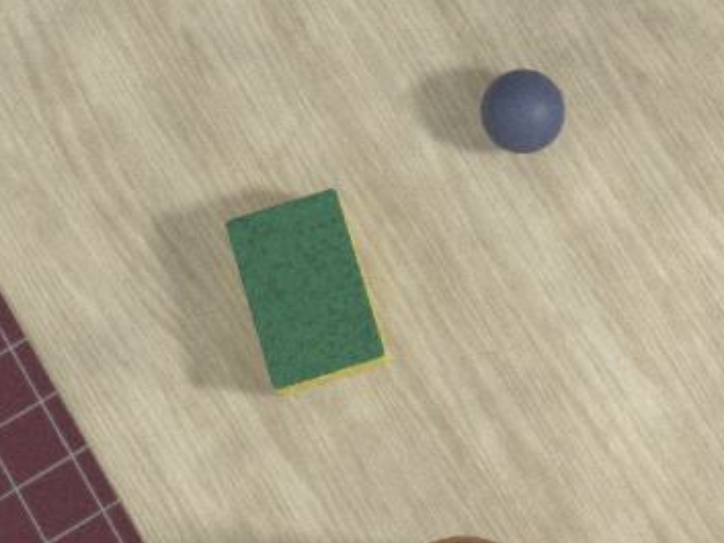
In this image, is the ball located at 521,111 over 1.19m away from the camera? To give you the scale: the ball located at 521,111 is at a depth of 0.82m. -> no
